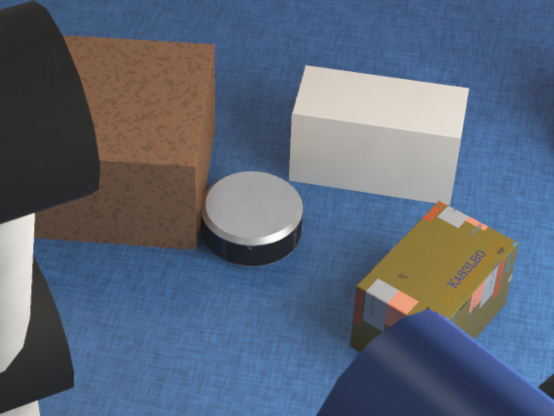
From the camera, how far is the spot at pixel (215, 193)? 1.282m
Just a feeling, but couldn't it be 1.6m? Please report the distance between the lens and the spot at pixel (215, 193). 1.282m
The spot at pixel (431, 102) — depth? 1.296m
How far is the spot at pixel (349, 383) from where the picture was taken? 0.561m
